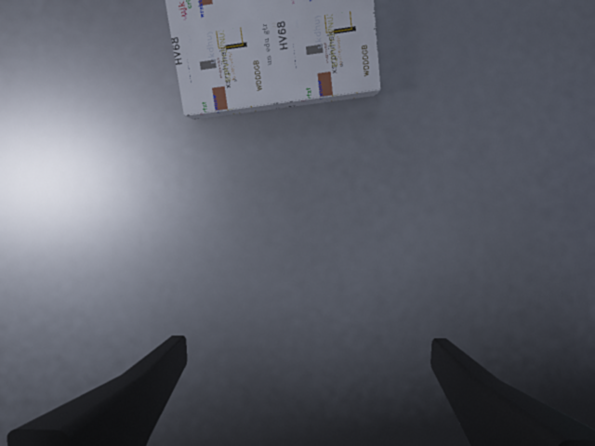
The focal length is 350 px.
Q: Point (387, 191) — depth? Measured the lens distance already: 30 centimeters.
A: 30 centimeters.
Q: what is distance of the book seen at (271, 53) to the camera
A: 26.5 centimeters.
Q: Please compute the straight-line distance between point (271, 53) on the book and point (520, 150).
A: 21.7 centimeters.
